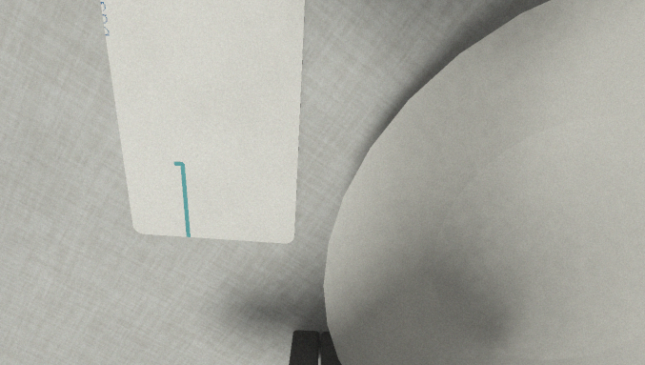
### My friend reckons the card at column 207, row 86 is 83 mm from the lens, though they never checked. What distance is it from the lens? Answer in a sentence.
It's about 104 mm away.

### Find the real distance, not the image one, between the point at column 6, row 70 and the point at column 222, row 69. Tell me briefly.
About 62 mm, straight-line.

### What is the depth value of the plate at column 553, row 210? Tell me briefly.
Maybe 113 mm.

